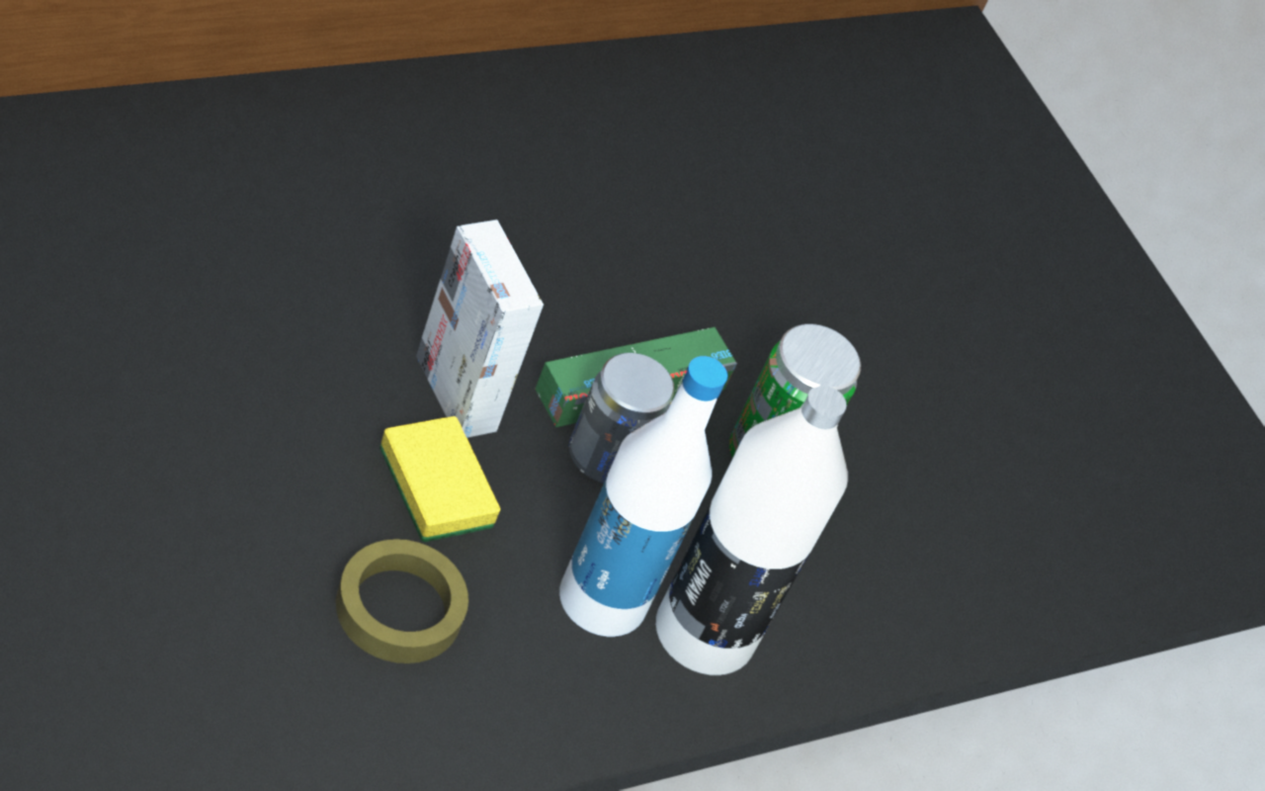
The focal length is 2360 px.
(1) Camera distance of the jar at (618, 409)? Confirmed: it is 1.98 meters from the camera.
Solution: 1.98 meters.
